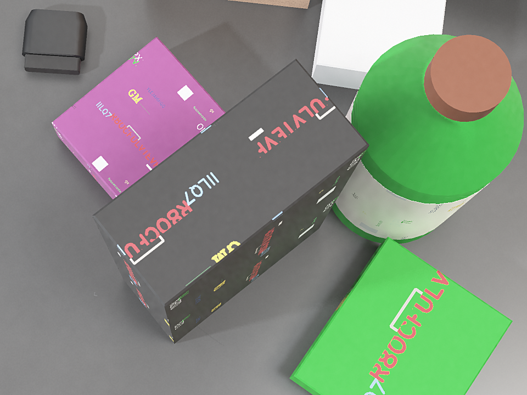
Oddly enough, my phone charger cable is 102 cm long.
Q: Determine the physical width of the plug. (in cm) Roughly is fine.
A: 3 cm.
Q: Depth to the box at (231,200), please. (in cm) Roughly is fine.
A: 41 cm.
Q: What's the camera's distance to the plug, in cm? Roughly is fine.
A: 60 cm.
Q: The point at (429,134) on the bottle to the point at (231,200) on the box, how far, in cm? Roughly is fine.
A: 9 cm.
